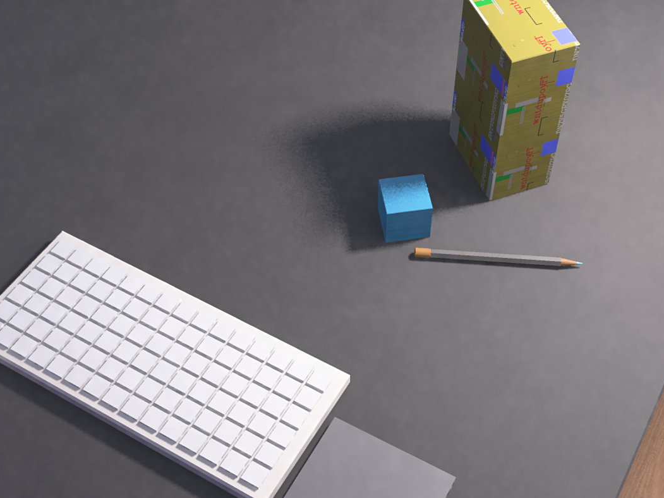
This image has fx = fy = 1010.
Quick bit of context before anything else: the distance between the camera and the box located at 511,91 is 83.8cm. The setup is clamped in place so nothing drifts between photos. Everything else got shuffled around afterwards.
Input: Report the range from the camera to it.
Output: 83.8cm
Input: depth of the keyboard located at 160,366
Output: roughly 82.5cm
